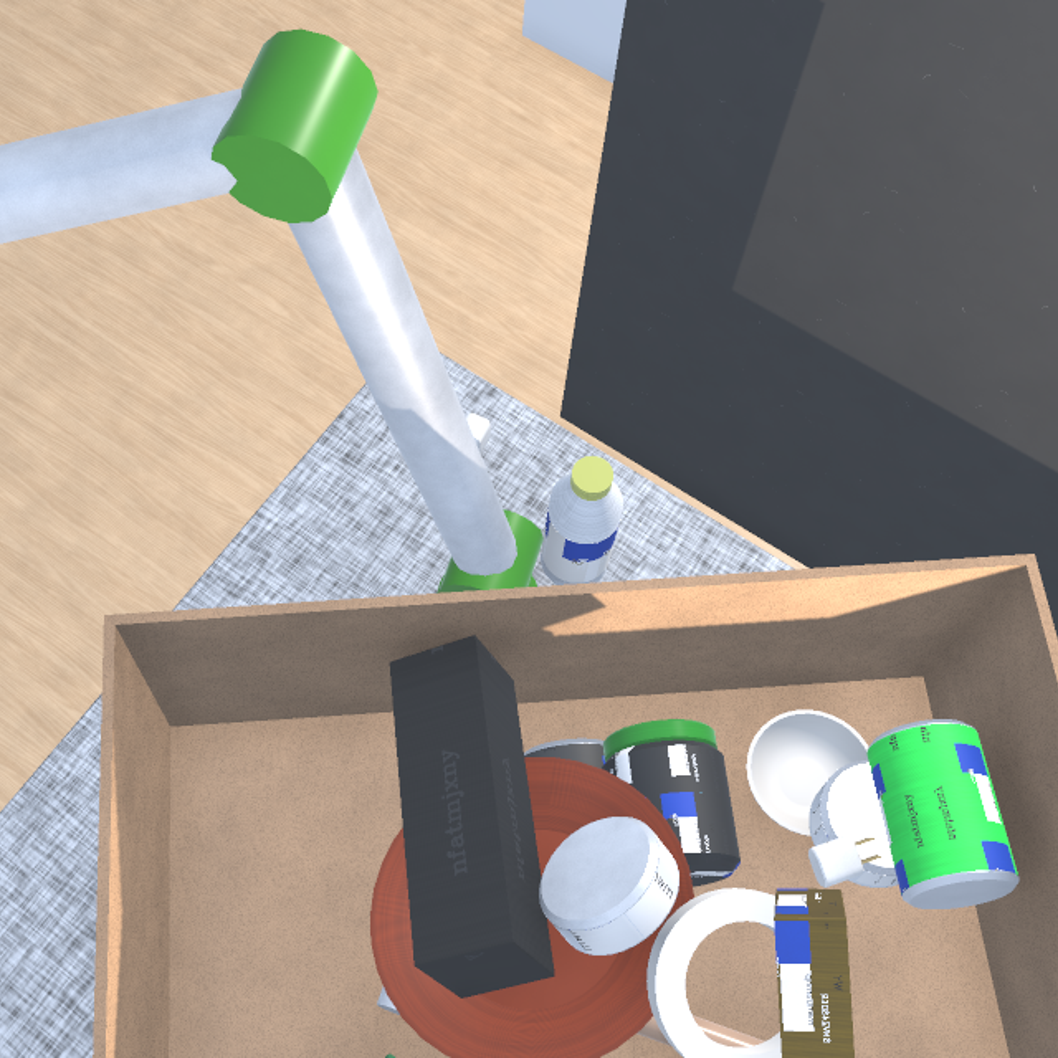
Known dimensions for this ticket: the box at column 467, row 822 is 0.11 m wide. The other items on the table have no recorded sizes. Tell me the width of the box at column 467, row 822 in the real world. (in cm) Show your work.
Physical size ≈ 11.0 cm (as stated)
So the width is 11.0 cm.
